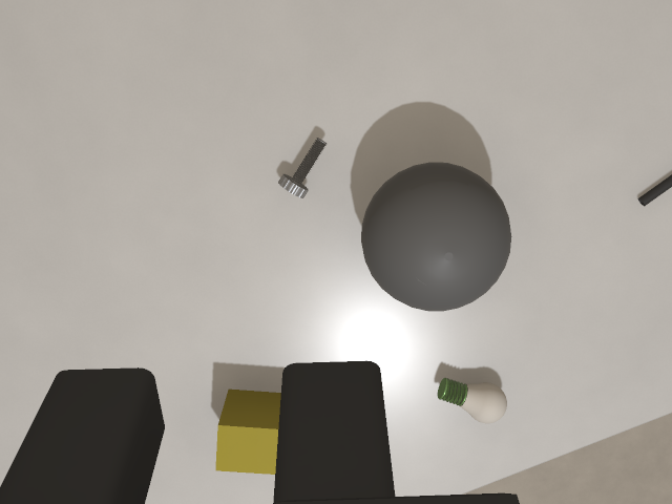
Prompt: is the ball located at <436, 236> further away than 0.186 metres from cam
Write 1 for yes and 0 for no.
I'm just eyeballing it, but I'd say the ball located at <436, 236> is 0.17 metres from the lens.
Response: 1

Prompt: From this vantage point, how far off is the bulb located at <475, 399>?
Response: around 0.341 metres

